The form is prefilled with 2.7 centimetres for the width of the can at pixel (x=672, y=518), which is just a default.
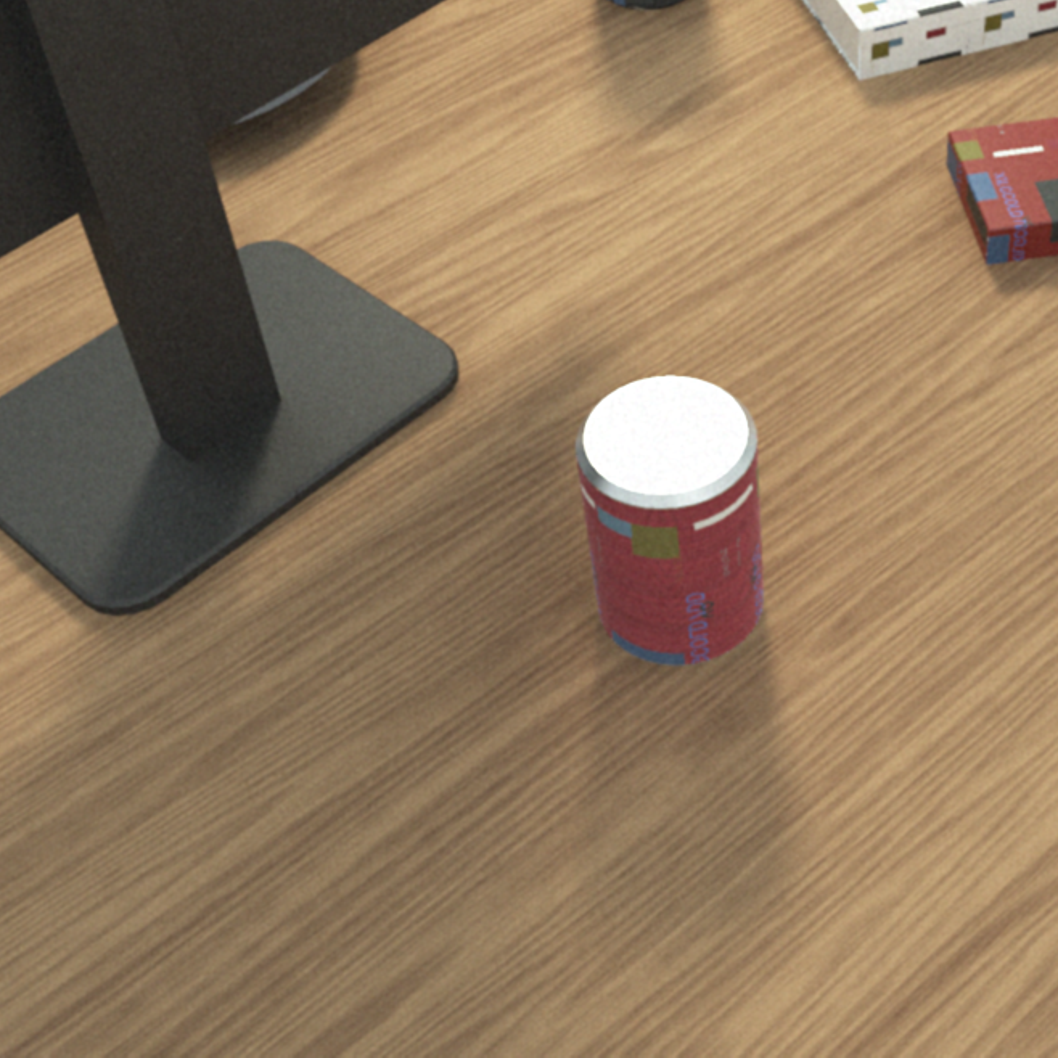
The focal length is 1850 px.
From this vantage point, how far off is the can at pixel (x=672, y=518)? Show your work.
Real size: about 7.0 cm
Edges: (587, 525), (759, 518)
Size in the image = sqrt((759 - 587)^2 + (525 - 518)^2) = 172 px
Distance = focal length * real size / size in the image = 1850 * 7.0 / 172 = 75.3 cm
